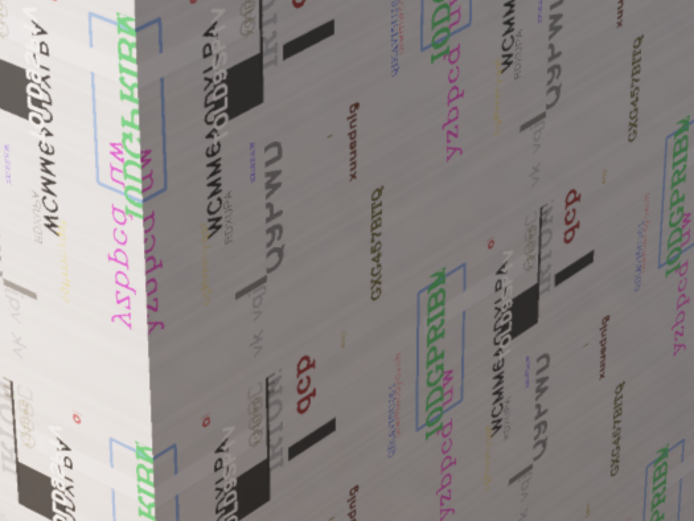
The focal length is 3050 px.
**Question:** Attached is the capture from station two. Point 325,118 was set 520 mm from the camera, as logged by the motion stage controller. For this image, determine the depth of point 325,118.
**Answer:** I'll go with the given 520 mm.

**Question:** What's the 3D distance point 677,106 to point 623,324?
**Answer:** Straight line: 47 mm.

